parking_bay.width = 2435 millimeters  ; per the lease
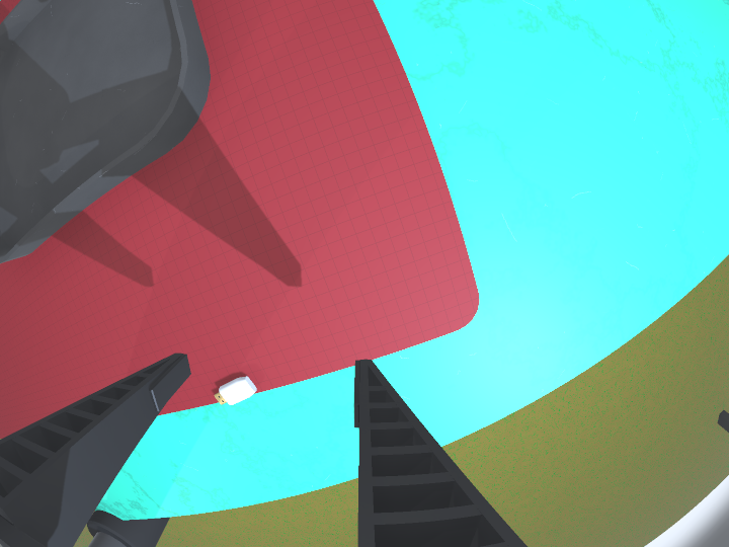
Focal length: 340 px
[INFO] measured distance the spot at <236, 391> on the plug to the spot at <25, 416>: 306 millimeters
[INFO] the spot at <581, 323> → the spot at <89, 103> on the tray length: 352 millimeters
